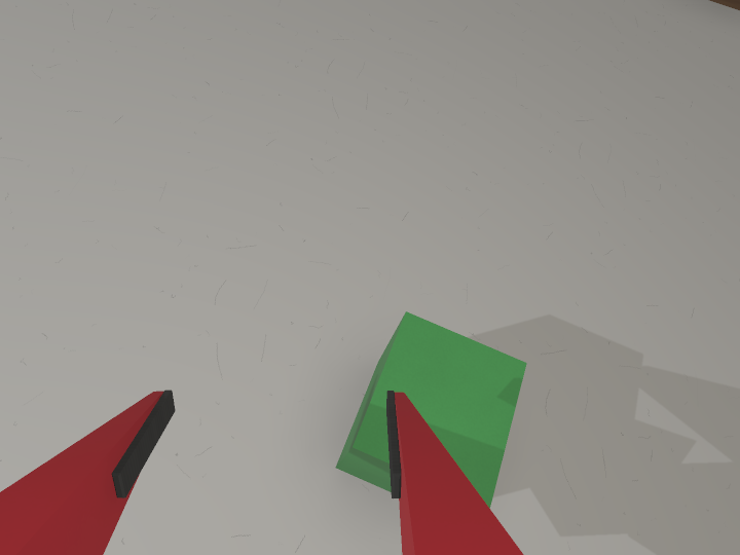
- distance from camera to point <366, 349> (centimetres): 27.9
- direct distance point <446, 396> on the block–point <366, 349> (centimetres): 8.7
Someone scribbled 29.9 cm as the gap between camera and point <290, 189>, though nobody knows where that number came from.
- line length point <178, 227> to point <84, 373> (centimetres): 9.3
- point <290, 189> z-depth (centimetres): 31.7
